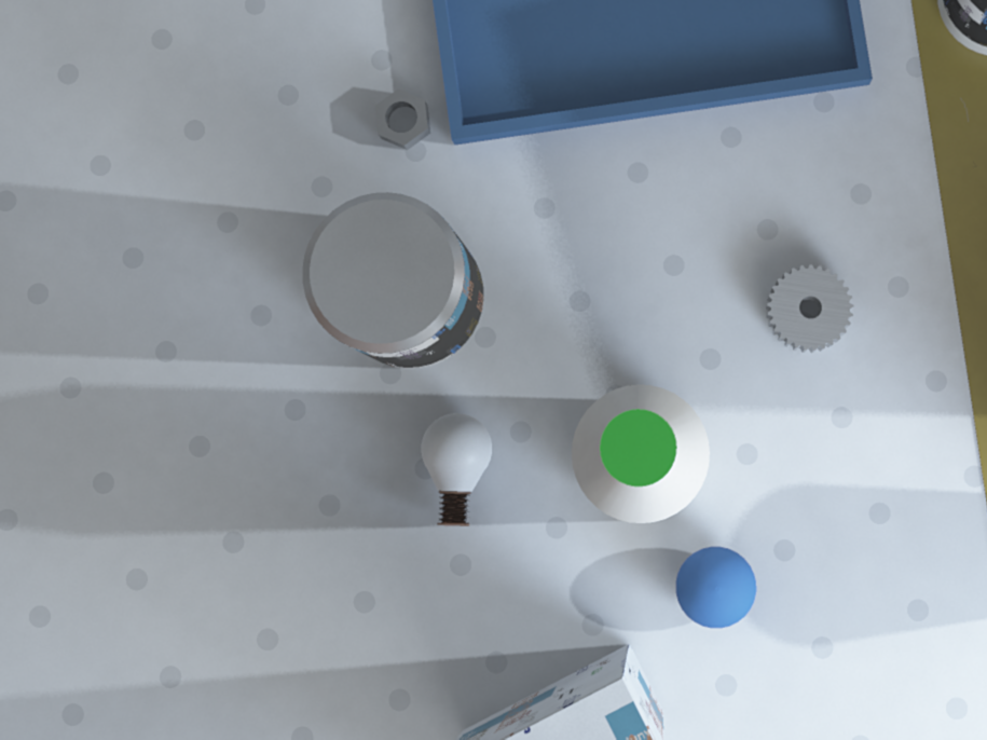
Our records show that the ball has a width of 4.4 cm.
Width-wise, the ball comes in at 4.4 cm.
